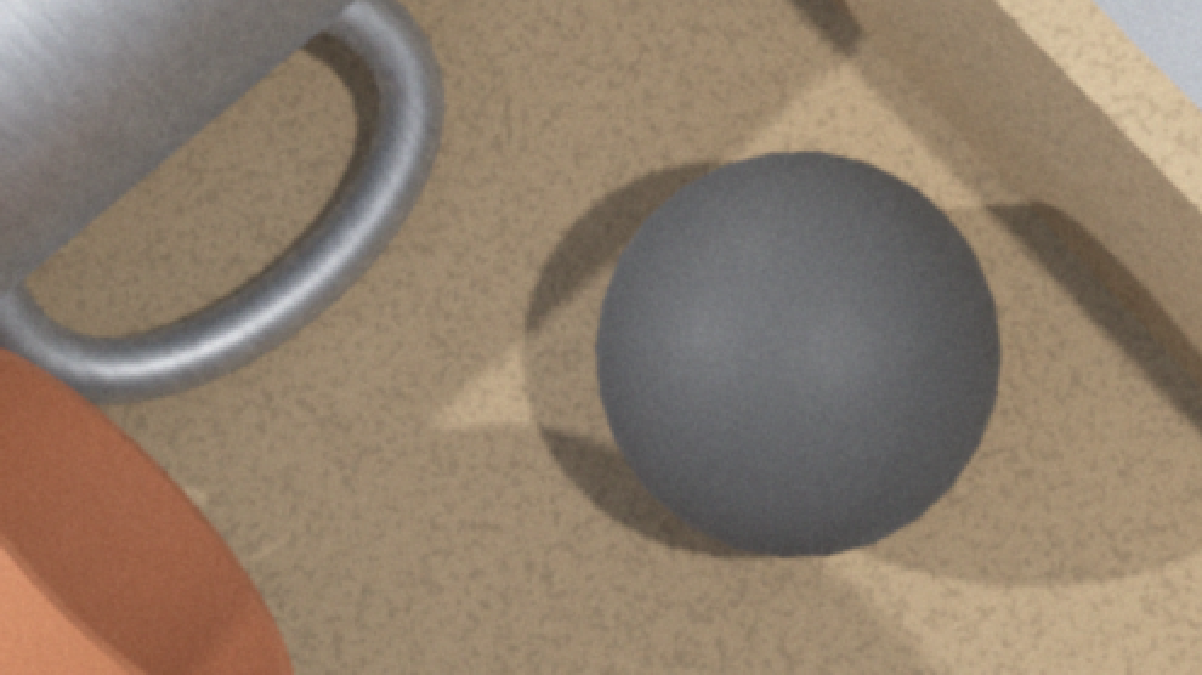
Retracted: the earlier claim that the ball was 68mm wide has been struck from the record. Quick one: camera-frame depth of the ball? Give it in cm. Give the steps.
Physical size ≈ 5.5 cm
Edges: (655, 497), (940, 212)
Size in pixels = sqrt((940 - 655)^2 + (497 - 212)^2) = 403 px
Focal length ≈ 2590 px
Distance from the camera = focal length * physical size / size in pixels = 2590 * 5.5 / 403 = 35.3 cm
